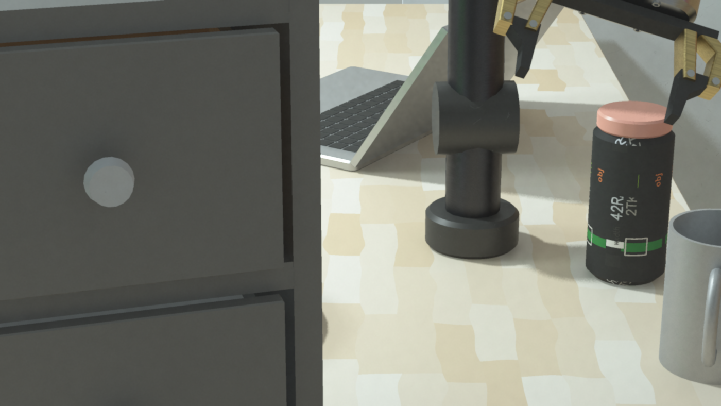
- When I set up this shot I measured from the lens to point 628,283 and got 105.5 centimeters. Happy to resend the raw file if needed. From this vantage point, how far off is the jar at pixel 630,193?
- The camera is 103.1 centimeters from the jar at pixel 630,193.
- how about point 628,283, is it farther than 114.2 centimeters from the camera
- No
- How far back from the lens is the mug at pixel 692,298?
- It's 90.7 centimeters away.
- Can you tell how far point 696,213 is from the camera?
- The depth is 94.6 centimeters.
